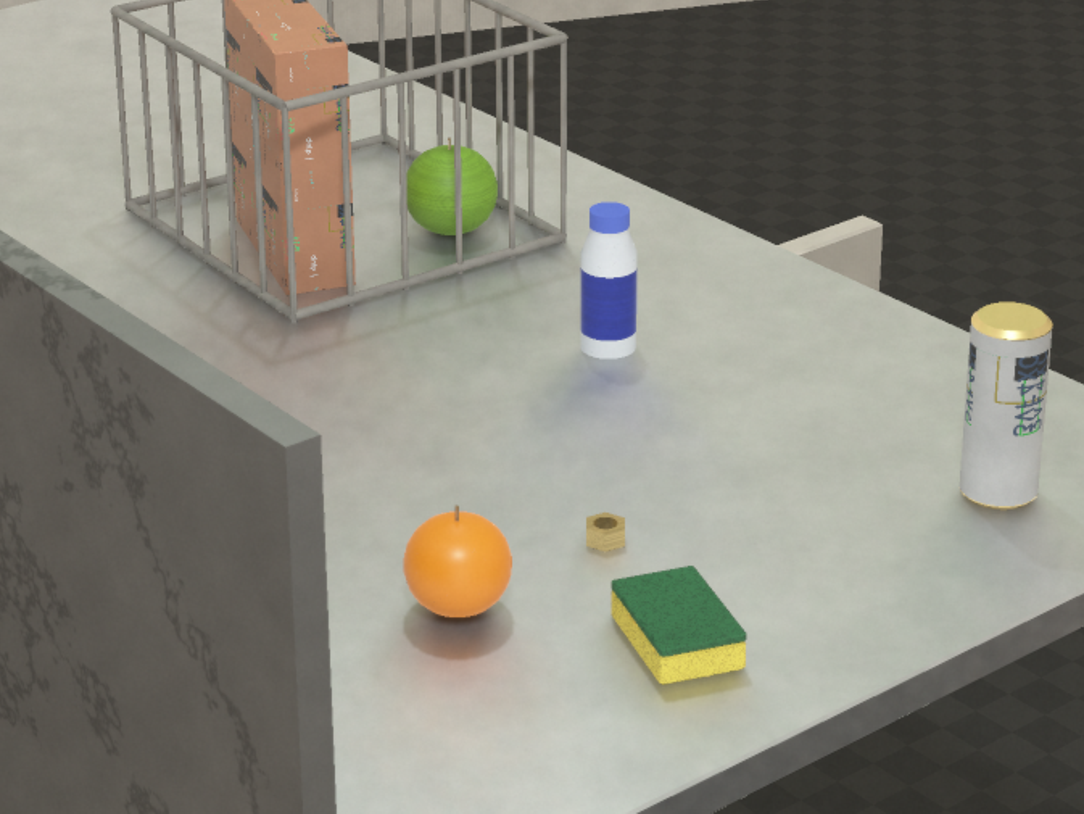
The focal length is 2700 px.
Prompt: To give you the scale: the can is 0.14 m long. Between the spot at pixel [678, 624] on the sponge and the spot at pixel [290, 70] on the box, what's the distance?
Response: 0.62 m

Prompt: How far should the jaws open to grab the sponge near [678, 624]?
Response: 0.07 m

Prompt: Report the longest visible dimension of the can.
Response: 0.14 m

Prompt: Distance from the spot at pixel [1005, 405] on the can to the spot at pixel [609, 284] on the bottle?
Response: 0.35 m

